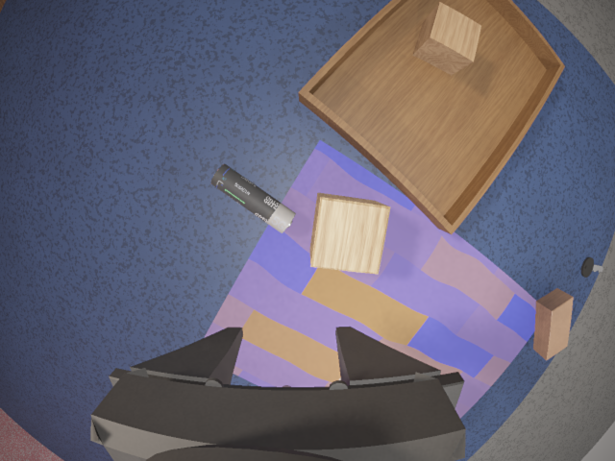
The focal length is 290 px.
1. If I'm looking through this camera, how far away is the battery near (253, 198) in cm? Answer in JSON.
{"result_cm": 20.2}
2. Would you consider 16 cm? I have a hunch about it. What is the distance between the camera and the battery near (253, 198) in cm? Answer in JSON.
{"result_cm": 20.2}
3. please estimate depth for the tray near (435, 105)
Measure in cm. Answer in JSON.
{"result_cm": 20.4}
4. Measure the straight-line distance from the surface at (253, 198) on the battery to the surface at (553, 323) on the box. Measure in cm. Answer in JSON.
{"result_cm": 31.7}
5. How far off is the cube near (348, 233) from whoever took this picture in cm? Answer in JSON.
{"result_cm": 18.1}
